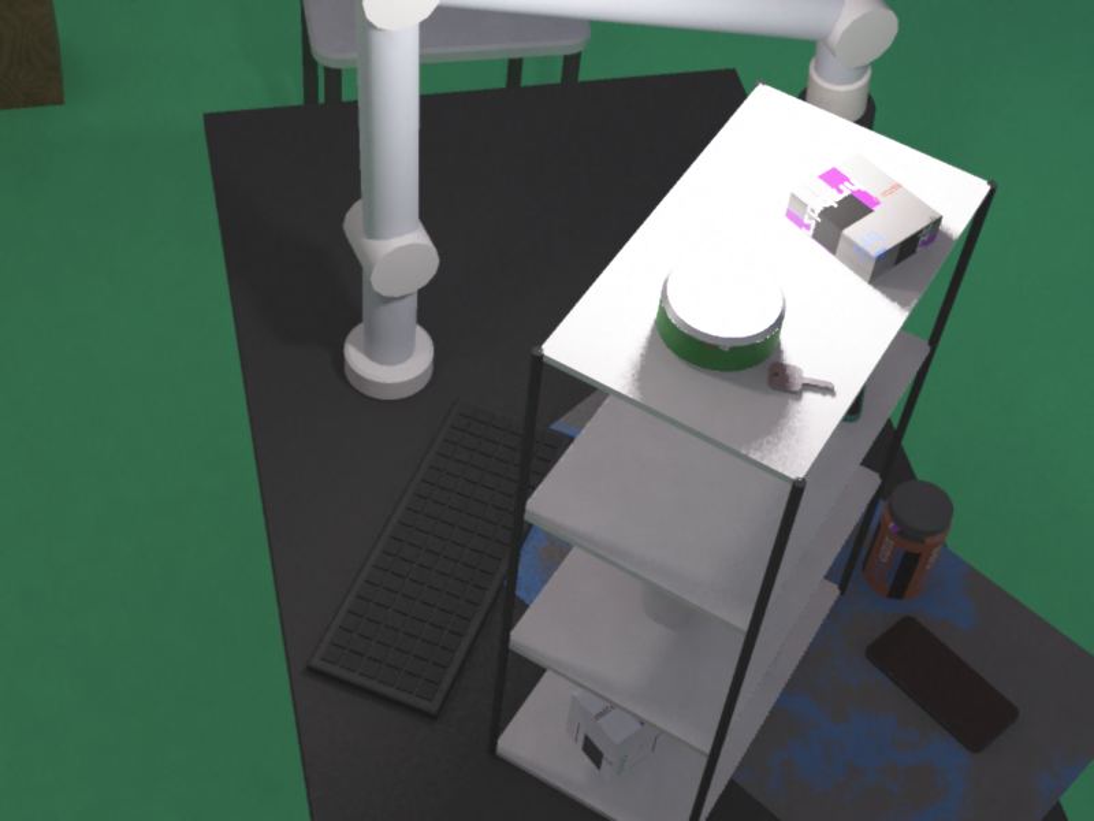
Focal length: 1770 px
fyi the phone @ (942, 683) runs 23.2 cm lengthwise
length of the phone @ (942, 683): 23.2 cm
